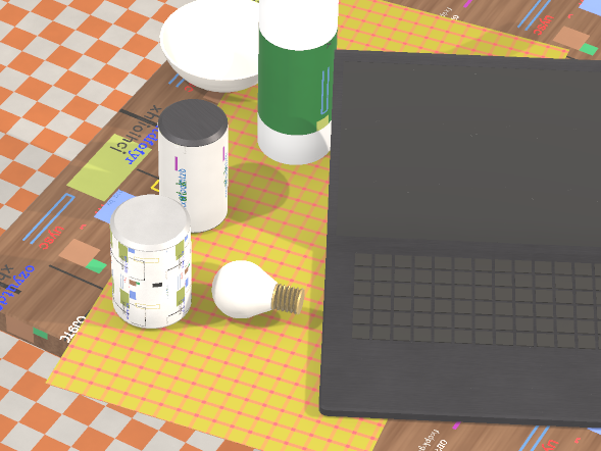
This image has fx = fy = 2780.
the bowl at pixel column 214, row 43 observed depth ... 2.88 meters
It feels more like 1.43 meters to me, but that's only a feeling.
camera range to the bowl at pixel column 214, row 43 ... 2.88 meters
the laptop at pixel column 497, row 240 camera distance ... 2.65 meters
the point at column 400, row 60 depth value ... 2.59 meters
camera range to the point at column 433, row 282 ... 2.63 meters
